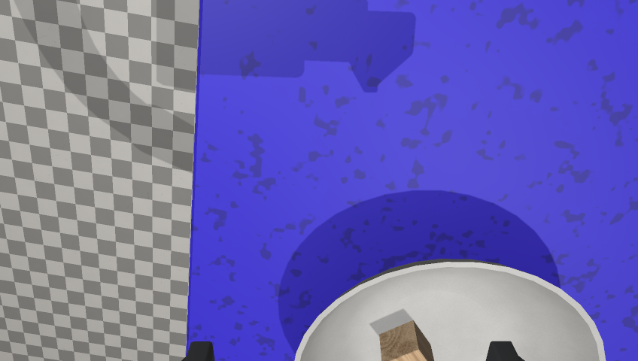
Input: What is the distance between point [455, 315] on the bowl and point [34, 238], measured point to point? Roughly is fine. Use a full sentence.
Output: The straight-line distance between point [455, 315] on the bowl and point [34, 238] is 48 inches.
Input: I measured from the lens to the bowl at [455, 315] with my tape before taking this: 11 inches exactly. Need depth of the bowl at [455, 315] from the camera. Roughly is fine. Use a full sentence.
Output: The camera is separated from the bowl at [455, 315] by 11 inches.
